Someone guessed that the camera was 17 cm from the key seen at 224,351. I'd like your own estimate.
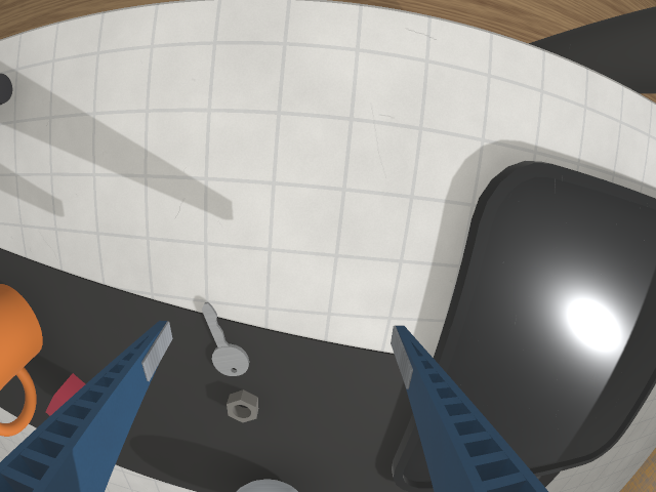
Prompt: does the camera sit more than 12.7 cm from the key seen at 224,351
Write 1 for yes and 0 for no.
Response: 1

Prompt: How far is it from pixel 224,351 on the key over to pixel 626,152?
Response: 29.1 cm

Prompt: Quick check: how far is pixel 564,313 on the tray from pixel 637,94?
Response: 15.9 cm

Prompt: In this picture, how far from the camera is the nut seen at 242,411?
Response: 21.4 cm

